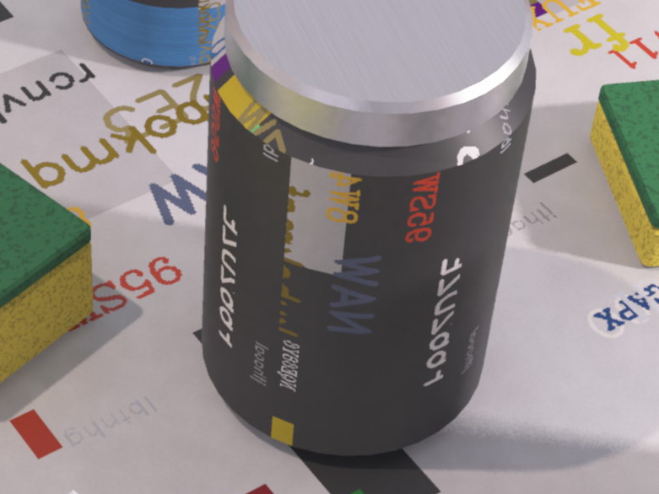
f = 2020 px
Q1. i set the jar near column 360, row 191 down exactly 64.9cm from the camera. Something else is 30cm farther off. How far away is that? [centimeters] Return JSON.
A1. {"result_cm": 94.9}

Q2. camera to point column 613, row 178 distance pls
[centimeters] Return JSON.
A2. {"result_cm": 85.9}

